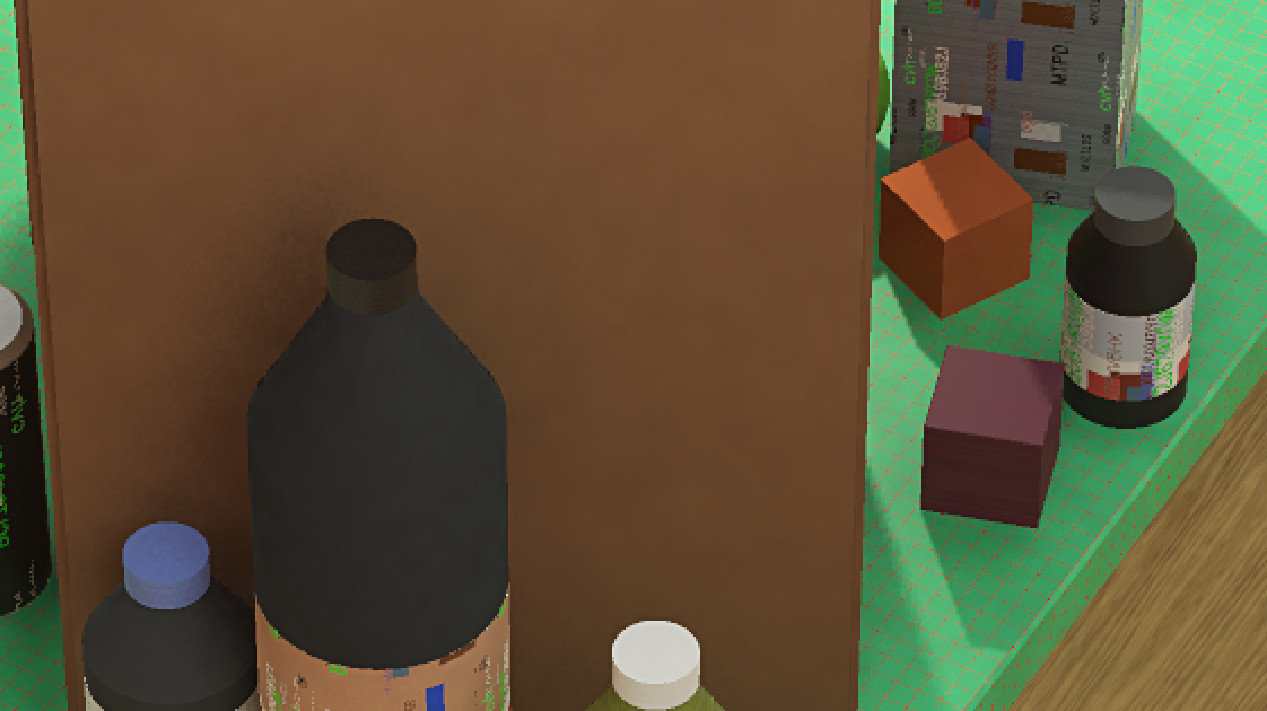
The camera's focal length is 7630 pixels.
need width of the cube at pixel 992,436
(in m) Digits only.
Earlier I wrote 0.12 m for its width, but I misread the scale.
0.05
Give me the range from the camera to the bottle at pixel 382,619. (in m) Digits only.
2.58
